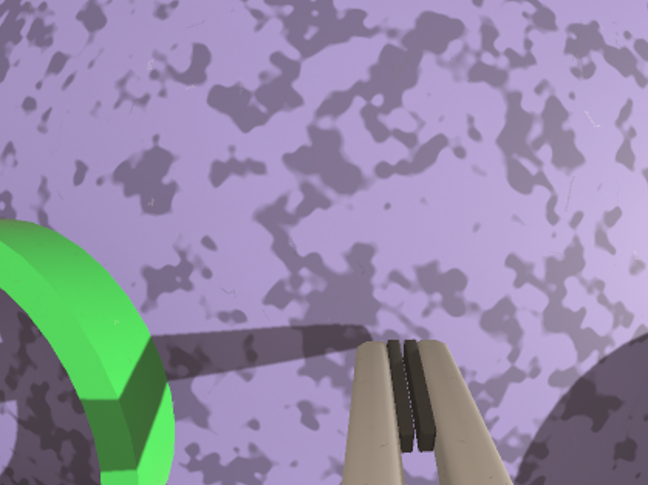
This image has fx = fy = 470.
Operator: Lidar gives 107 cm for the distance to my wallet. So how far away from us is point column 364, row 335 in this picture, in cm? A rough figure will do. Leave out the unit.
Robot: 10
